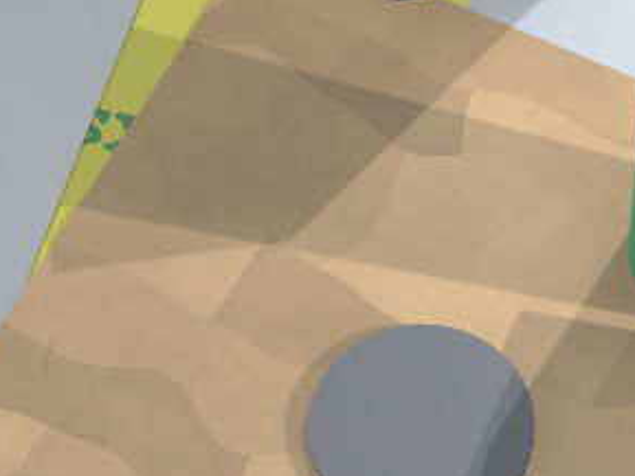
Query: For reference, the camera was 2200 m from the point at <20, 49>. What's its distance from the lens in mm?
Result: That 2200 m doesn't fit this picture. I'd estimate 2232 mm.
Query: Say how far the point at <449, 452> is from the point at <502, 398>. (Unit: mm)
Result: 31 mm
